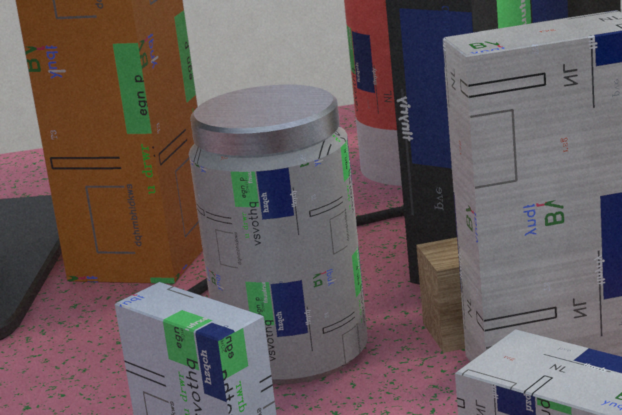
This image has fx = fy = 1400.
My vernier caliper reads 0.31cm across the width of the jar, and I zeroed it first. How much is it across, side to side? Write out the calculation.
0.31cm can't be right, so I'll go by the picture.
Depth ≈ 70.1 cm
Edges: (202, 245), (355, 223)
Size in pixels = √((355 - 202)² + (245 - 223)²) = 155 px
Actual size = depth · size in pixels / focal length = 70.1 · 155 / 1400 = 7.8 cm
